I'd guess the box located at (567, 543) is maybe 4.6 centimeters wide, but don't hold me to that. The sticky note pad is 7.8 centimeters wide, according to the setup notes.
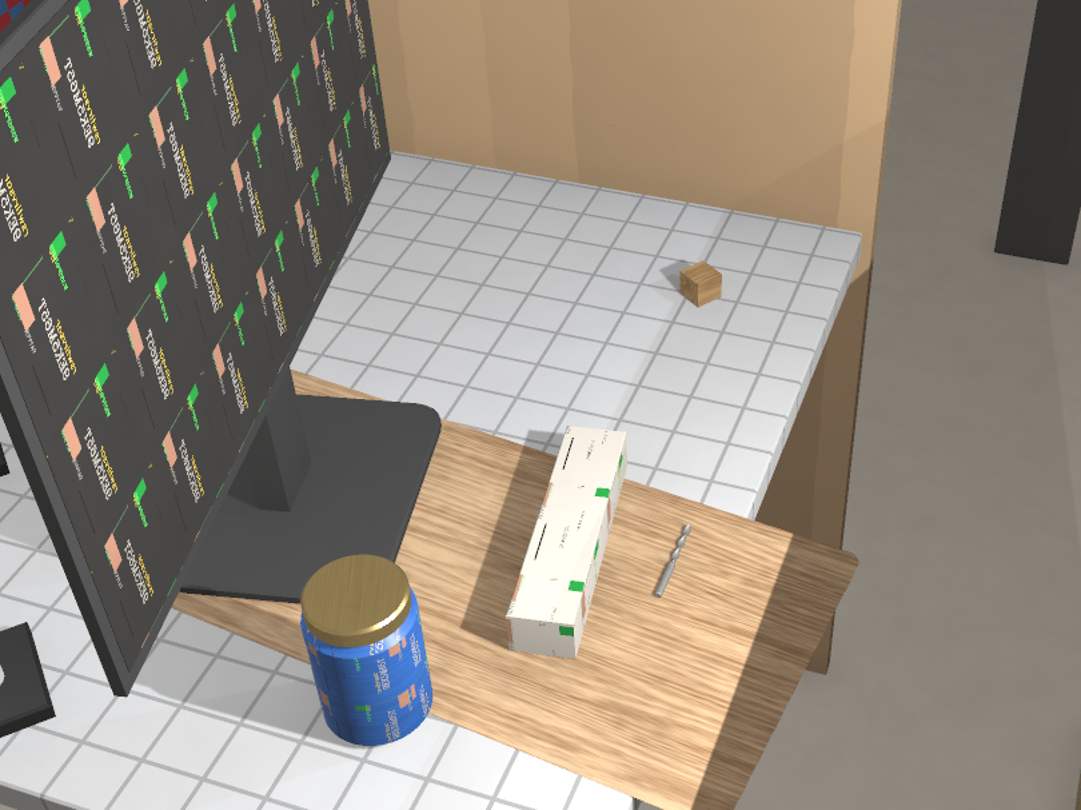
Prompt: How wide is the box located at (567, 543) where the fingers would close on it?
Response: Approx. 5.3 centimeters.

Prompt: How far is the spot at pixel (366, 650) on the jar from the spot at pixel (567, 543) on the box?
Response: Approx. 19.6 centimeters.

